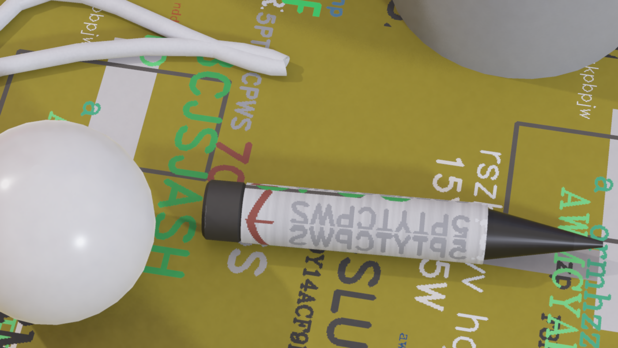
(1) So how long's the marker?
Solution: 11.6 centimeters
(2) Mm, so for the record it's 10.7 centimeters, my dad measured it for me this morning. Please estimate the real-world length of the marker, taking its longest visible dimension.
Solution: 10.7 centimeters
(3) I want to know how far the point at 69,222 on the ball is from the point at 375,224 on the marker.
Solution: 8.4 centimeters
